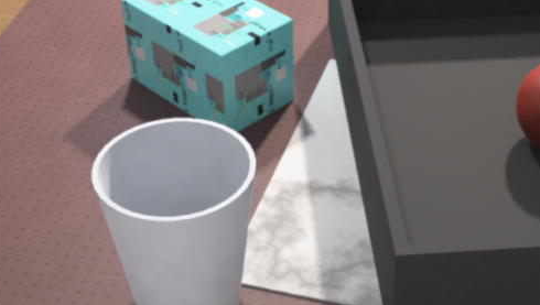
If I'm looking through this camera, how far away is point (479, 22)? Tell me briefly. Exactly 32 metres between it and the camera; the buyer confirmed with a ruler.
About 0.886 metres, going by the photo. Is 32 metres a typo?
